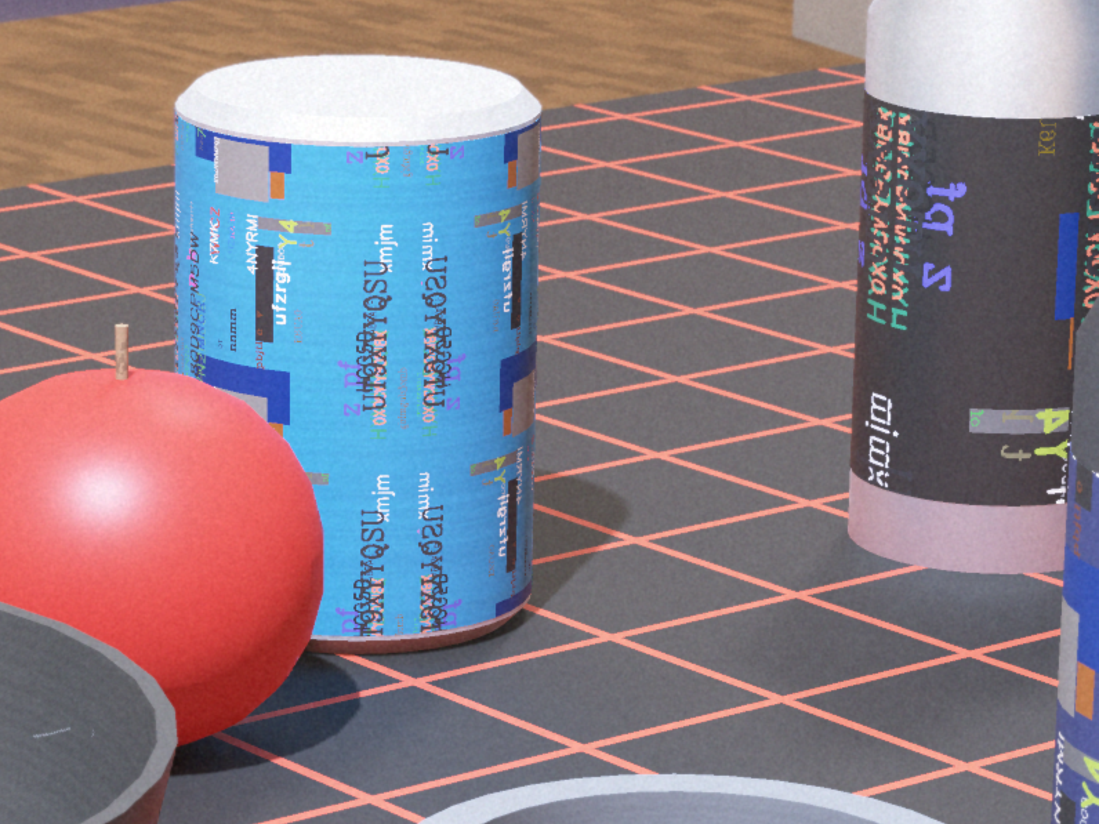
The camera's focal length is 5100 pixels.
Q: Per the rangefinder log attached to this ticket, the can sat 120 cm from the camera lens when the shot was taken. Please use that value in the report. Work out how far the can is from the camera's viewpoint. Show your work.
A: Depth ≈ 120.0 cm (from the question)
So the depth is 120.0 cm.
